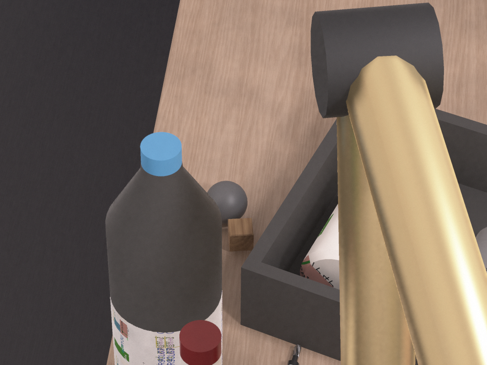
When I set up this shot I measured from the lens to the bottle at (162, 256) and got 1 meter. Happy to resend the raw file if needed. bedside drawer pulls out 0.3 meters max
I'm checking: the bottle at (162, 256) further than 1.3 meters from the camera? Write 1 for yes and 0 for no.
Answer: 0
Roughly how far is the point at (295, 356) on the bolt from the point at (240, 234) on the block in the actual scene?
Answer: 0.1 meters
